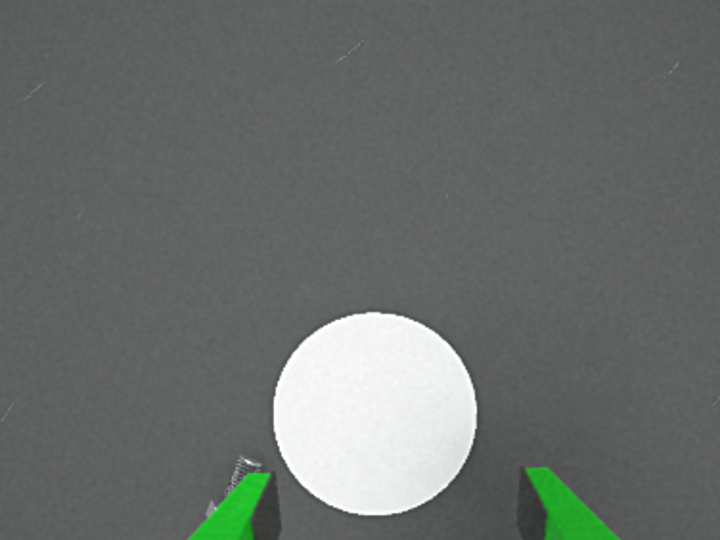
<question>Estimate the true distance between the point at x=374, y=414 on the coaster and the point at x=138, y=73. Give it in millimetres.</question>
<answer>247 millimetres</answer>
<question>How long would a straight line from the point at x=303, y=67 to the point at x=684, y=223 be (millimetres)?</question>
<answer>241 millimetres</answer>
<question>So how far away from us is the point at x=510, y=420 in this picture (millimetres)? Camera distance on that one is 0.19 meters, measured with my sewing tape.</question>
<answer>190 millimetres</answer>
